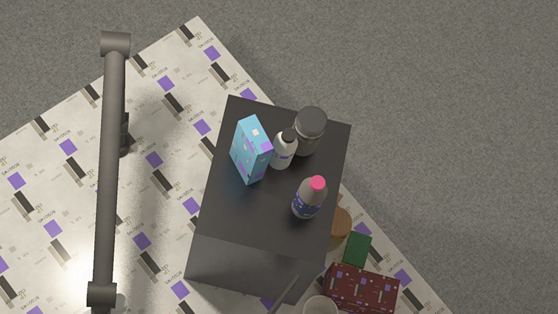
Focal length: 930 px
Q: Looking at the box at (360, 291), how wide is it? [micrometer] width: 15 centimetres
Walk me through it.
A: True span = 15.0 cm (your figure)
So the width is 15.0 cm.
